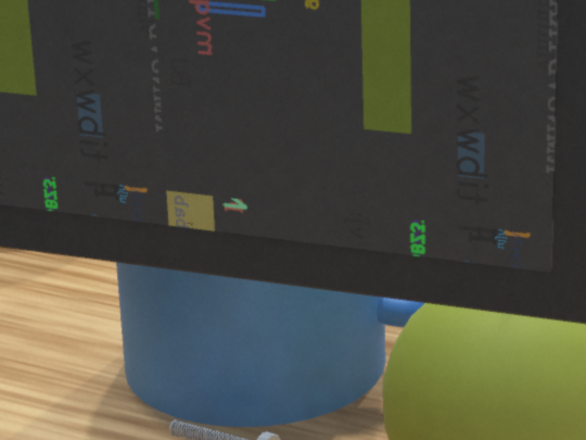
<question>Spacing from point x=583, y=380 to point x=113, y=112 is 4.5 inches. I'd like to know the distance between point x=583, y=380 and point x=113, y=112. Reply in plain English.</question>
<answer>The Euclidean distance from point x=583, y=380 to point x=113, y=112 measures 4.5 inches.</answer>
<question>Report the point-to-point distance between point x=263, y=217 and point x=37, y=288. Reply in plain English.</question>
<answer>The 3D distance between point x=263, y=217 and point x=37, y=288 comes to 8.3 inches.</answer>
